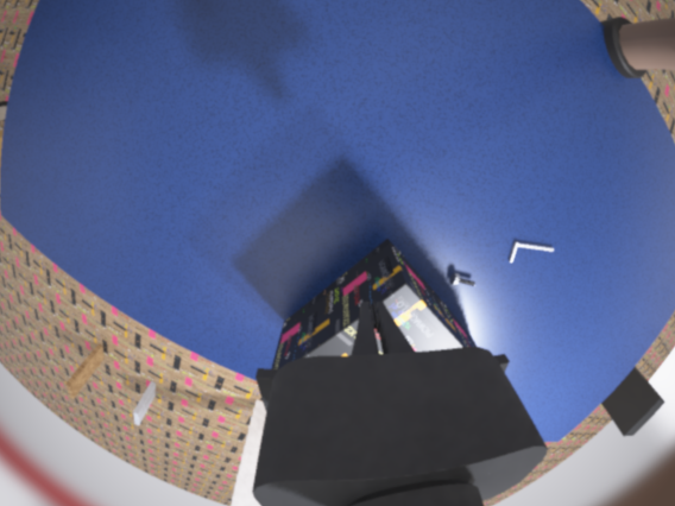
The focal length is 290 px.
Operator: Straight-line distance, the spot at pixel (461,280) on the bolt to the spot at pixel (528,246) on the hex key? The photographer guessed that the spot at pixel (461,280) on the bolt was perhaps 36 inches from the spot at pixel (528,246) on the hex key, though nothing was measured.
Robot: 3.8 inches
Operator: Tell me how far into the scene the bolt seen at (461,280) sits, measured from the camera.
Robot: 12.2 inches
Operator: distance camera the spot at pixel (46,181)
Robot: 10.6 inches
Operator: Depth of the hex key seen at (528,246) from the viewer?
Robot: 11.7 inches
